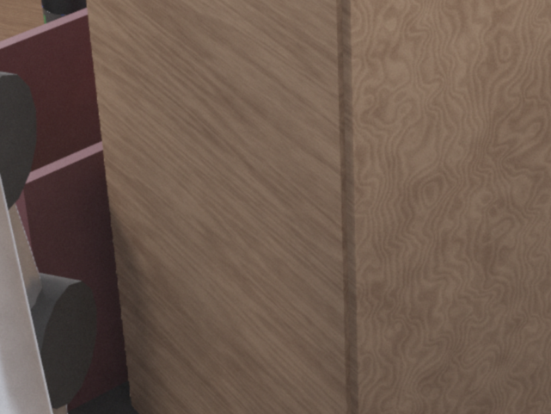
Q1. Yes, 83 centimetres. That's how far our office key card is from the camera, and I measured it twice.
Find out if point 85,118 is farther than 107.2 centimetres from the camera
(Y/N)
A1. Y

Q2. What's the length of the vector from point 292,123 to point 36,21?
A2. About 268.7 centimetres

